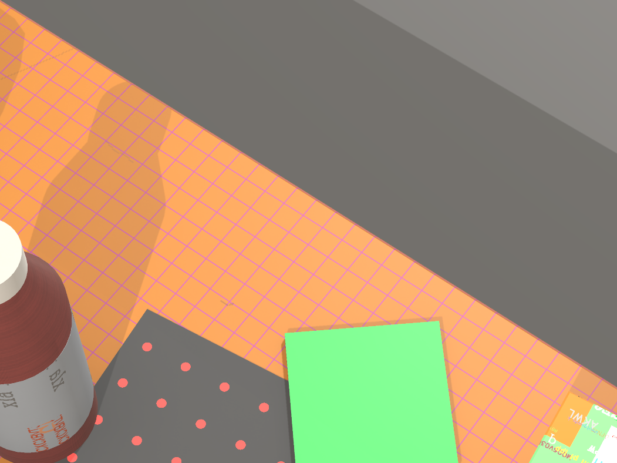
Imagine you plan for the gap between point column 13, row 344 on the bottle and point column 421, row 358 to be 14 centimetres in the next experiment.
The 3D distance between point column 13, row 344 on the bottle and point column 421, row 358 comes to 19 centimetres.
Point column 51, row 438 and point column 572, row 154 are 53 centimetres apart.
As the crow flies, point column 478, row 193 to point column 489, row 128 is 9 centimetres.
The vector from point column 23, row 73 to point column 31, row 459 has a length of 20 centimetres.
